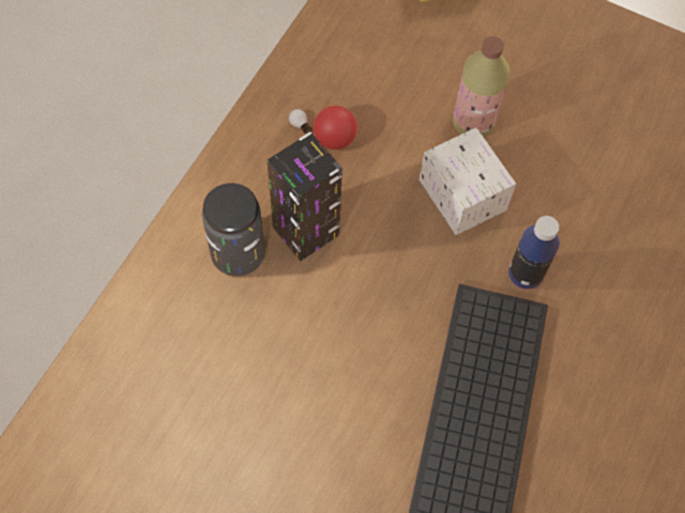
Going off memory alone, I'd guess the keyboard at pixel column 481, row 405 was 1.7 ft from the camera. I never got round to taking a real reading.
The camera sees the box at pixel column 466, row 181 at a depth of 4.7 ft.
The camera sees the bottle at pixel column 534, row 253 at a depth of 4.5 ft.
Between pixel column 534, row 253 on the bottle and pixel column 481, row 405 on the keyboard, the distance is 0.7 ft.
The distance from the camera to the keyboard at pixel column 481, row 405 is 4.5 ft.
